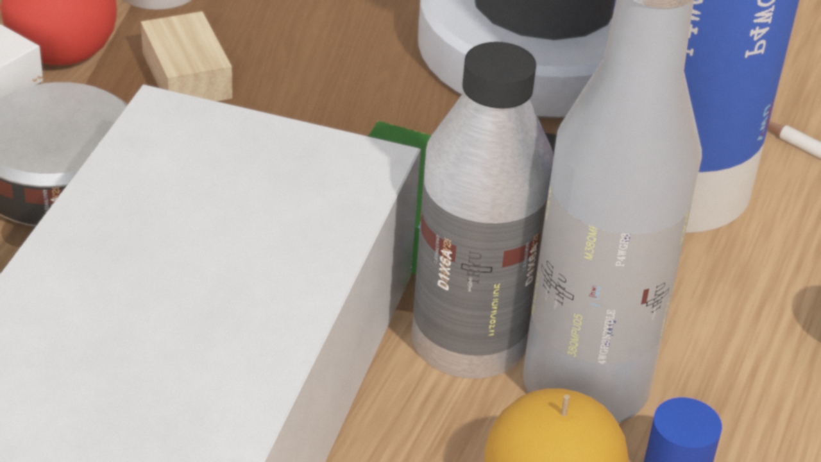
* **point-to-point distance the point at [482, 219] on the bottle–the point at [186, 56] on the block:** 27.5 cm
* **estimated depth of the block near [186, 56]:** 90.9 cm
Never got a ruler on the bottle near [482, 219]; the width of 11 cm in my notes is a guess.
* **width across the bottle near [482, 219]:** 5.4 cm
